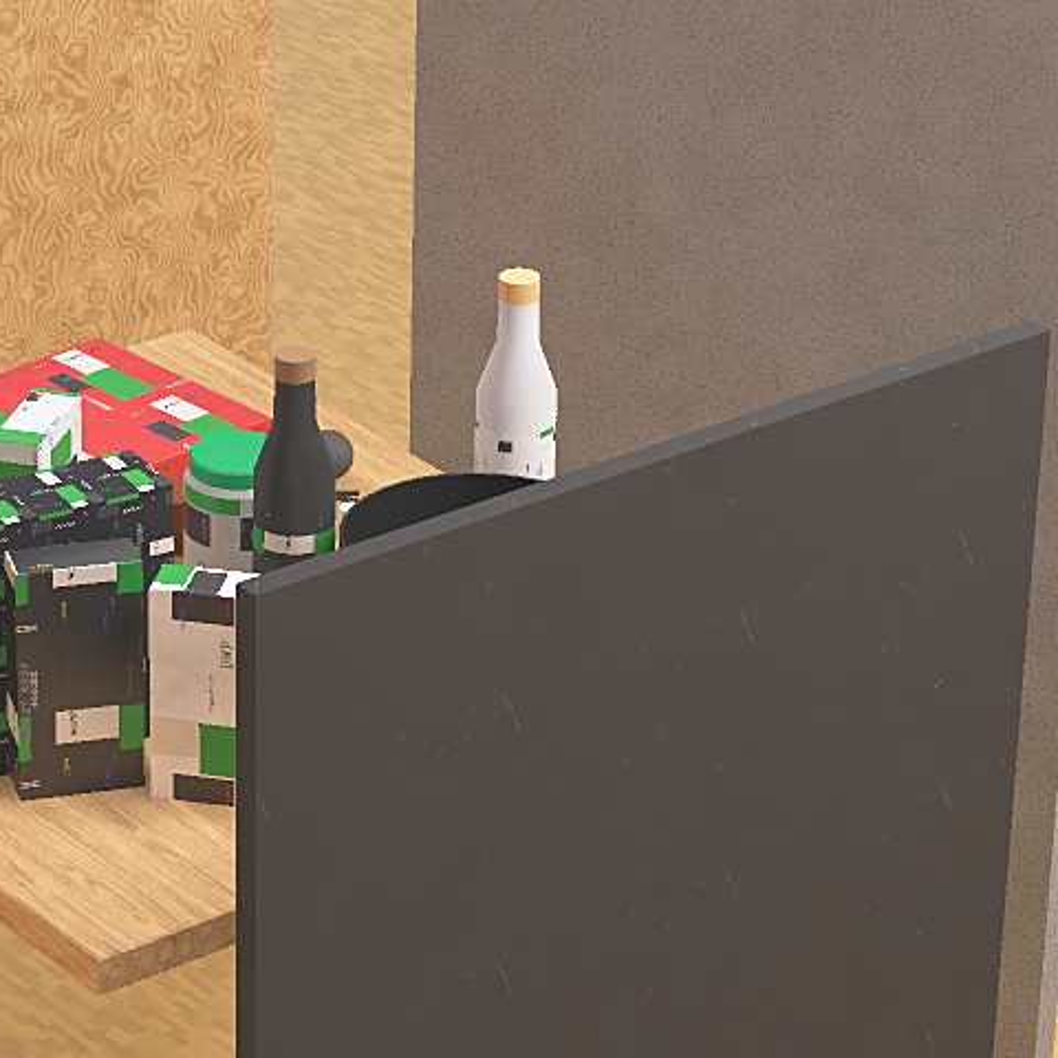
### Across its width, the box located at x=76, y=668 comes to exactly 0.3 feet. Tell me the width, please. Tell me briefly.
You said it's 0.3 feet.

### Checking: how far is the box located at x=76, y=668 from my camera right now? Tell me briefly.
Depth: 10.8 feet.

